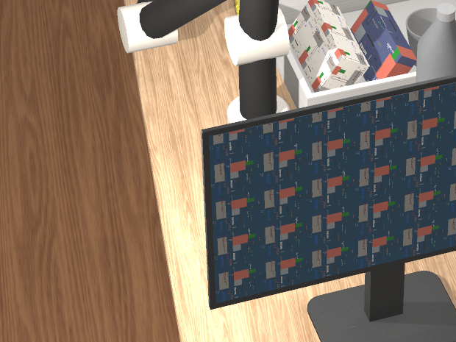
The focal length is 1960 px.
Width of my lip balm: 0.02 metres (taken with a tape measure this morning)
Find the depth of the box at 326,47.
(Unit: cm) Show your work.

True size ~ 10.8 cm
Opposite edges: (297, 58), (351, 31)
Apparent size = sqrt((351 - 297)**2 + (58 - 31)**2) = 60 px
Depth = focal length * true size / apparent size = 1960 * 10.8 / 60 = 352.8 cm
